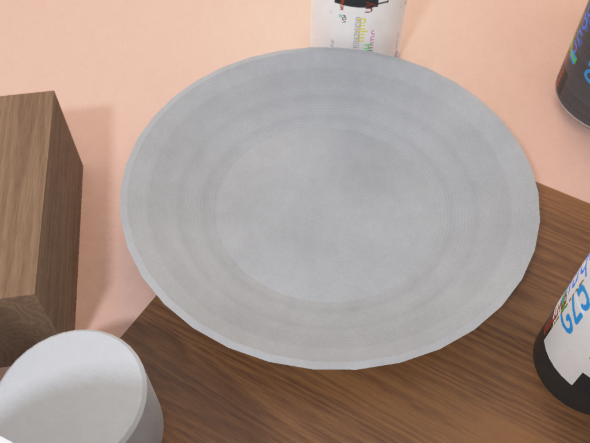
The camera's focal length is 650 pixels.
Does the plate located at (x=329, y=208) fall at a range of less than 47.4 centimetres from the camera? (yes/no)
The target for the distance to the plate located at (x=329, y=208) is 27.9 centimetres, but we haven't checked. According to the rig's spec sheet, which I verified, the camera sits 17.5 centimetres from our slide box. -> Yes
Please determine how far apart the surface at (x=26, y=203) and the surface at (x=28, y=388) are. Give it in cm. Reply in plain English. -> The direct distance between the surface at (x=26, y=203) and the surface at (x=28, y=388) works out to 7.3 centimetres.
